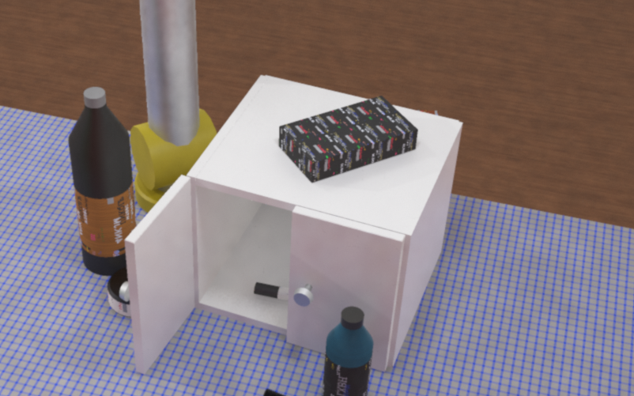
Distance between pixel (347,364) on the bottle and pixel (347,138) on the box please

1ft

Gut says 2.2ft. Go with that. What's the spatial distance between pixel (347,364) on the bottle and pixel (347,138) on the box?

1ft

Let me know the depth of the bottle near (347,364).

4.7ft

